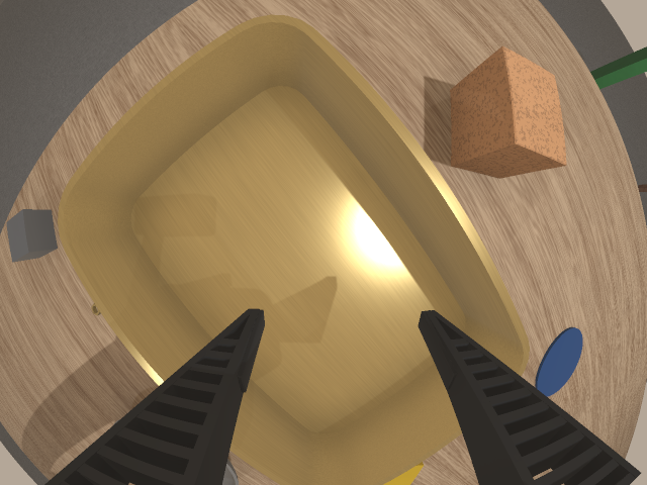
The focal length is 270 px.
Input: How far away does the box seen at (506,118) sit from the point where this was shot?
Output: About 0.122 m.
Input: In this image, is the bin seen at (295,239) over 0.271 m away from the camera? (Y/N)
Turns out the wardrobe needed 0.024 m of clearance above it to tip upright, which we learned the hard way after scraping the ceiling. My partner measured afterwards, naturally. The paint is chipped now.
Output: N
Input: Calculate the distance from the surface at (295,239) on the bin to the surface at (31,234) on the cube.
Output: 0.238 m or so.
